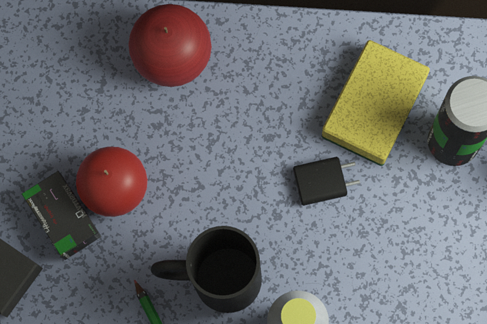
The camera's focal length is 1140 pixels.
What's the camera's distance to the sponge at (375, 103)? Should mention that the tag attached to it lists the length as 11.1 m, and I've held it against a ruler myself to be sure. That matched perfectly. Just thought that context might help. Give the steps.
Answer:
11.1 m can't be right, so I'll go by the picture.
Physical size ≈ 11.1 cm
Edge pixels: (350, 151), (399, 53)
Size in the image = sqrt((399 - 350)^2 + (151 - 53)^2) = 110 px
Depth = focal length * physical size / size in the image = 1140 * 11.1 / 110 = 115.0 cm
